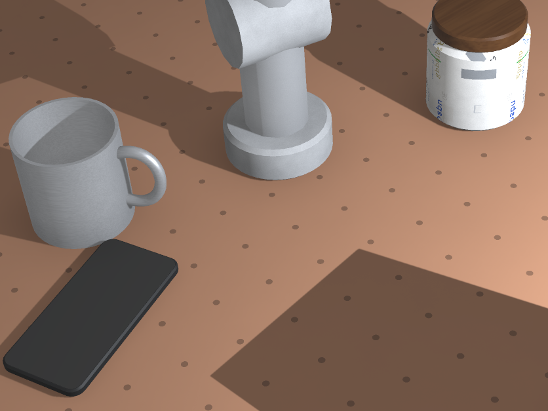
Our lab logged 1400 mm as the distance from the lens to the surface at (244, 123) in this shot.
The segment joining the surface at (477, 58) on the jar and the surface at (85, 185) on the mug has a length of 458 mm.
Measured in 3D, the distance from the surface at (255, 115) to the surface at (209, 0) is 142 mm.
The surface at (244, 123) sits 1400 mm from the camera.
